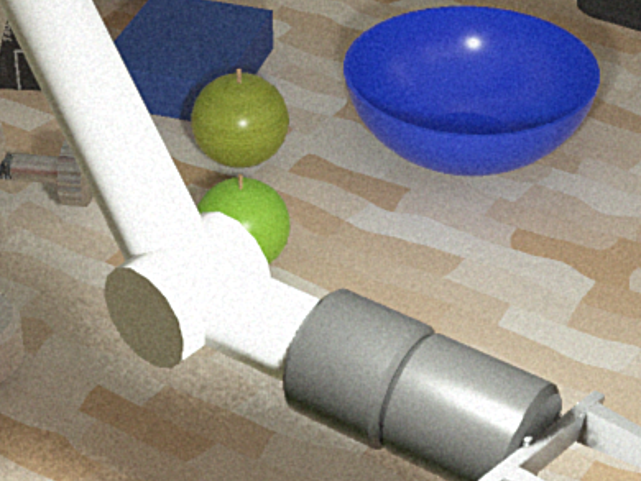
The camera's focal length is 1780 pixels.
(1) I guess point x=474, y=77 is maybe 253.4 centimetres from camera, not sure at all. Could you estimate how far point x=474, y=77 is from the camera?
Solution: Approx. 134.2 centimetres.
